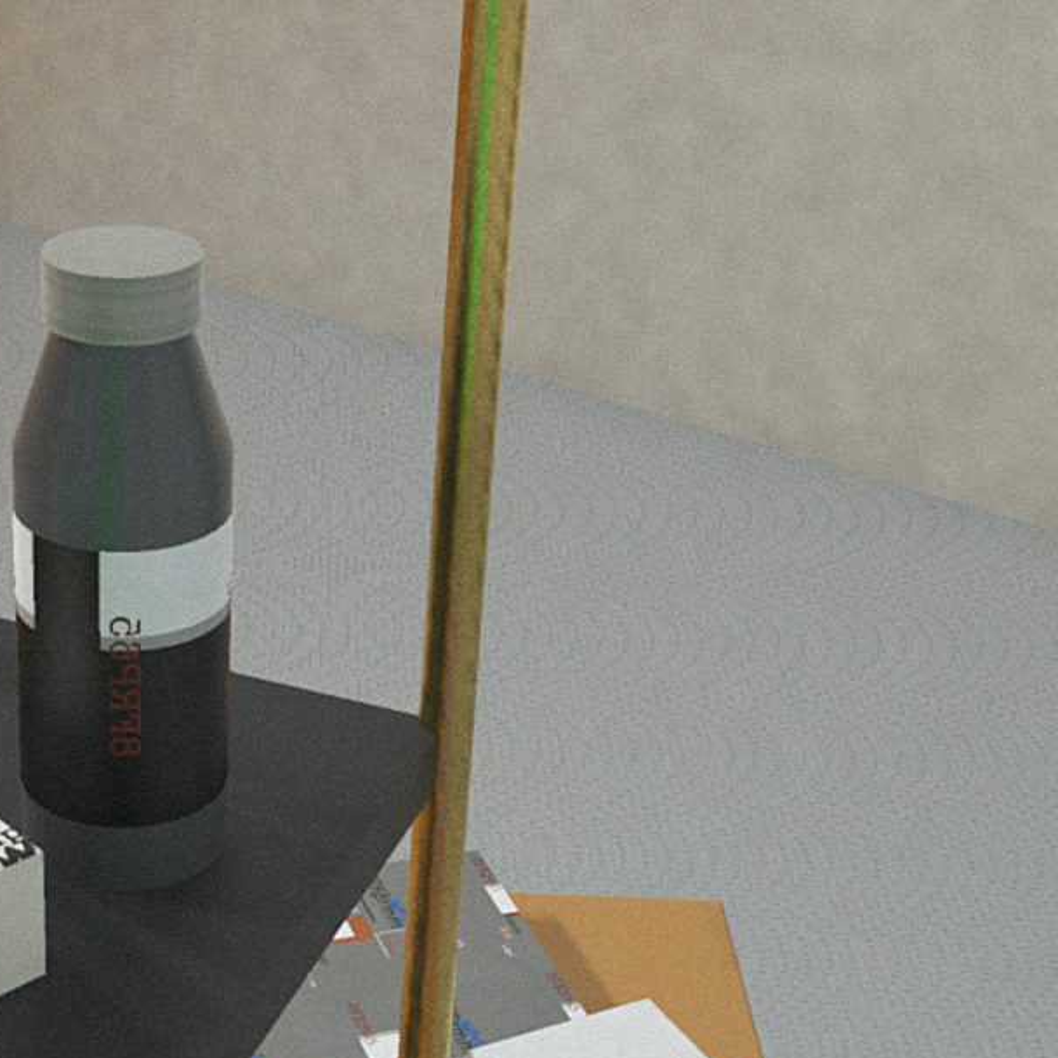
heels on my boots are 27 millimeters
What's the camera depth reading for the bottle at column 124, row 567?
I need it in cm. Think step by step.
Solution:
Physical span ≈ 13.2 cm
Endpoints: (123, 226), (123, 890)
Apparent span = 890 - 226 = 664 px
Focal length ≈ 2270 px
Distance from the camera = focal length · physical span / apparent span = 2270 · 13.2 / 664 = 45.1 cm
